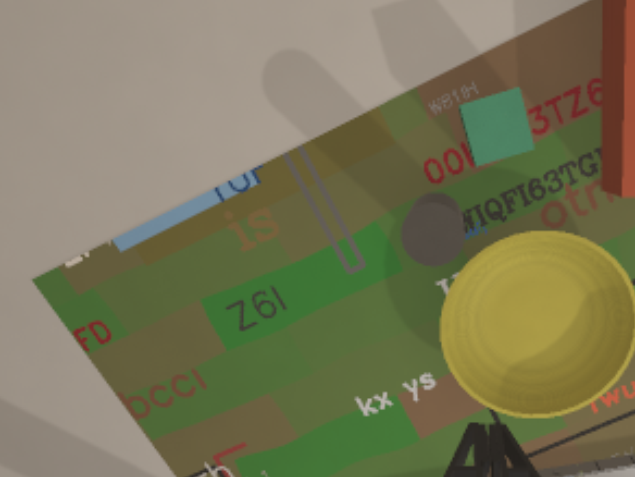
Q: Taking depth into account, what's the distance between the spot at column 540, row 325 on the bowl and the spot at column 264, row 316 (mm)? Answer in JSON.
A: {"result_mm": 180}
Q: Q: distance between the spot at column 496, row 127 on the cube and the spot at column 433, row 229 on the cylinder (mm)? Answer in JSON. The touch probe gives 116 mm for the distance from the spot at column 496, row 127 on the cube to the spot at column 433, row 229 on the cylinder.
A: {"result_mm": 116}
